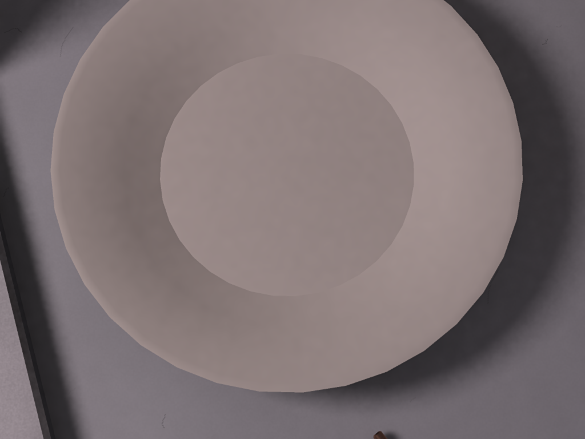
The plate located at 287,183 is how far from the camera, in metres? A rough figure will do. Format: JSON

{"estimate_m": 0.4}

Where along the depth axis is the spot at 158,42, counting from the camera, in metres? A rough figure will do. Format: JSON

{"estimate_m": 0.4}

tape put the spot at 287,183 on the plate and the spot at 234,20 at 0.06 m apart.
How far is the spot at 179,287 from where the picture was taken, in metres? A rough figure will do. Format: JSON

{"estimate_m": 0.37}

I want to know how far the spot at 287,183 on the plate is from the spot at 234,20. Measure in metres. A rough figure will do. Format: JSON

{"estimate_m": 0.06}

